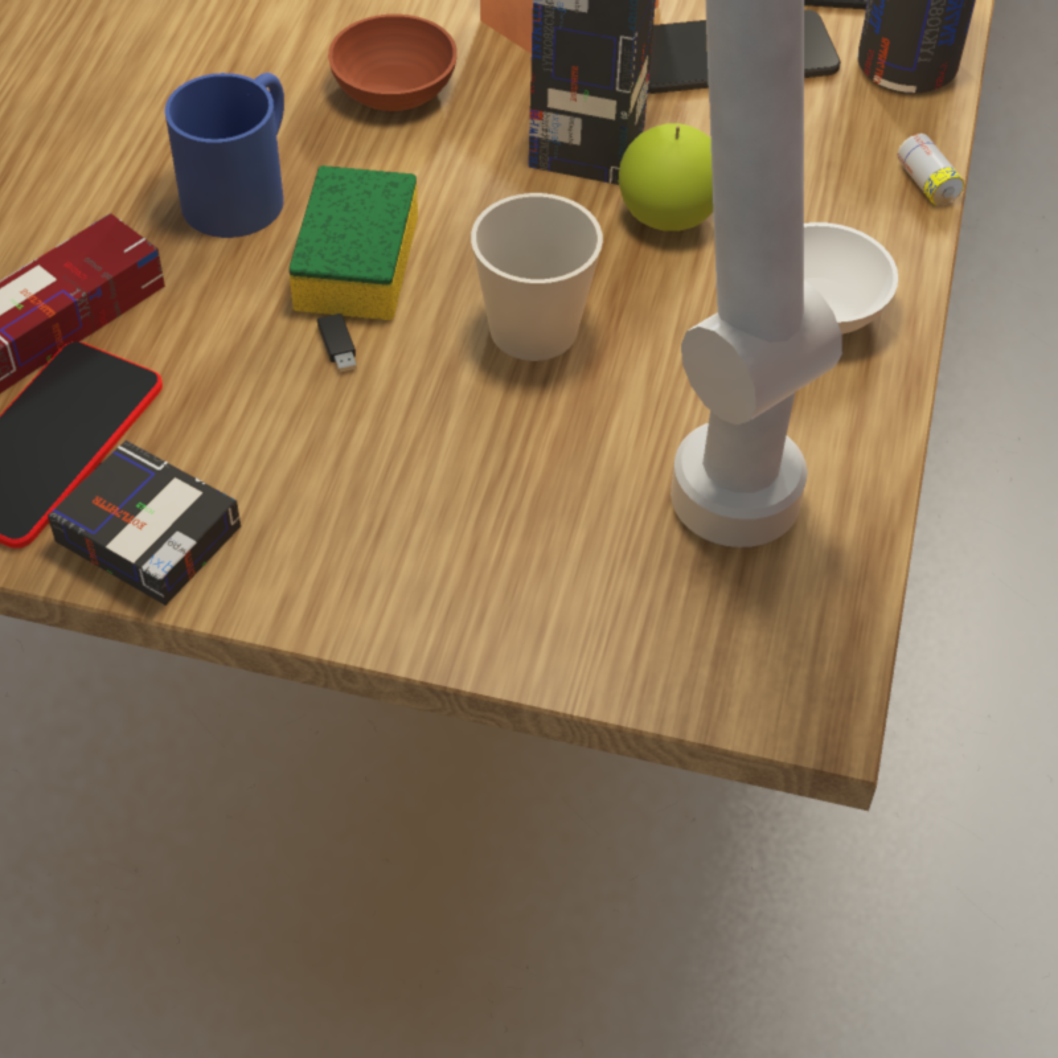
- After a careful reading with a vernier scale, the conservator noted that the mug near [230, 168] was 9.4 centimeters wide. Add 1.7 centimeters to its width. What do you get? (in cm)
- That would be 11.1 centimeters.
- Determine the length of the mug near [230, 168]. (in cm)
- 14.8 centimeters end to end.
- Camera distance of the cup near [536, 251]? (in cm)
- Depth: 159.4 centimeters.
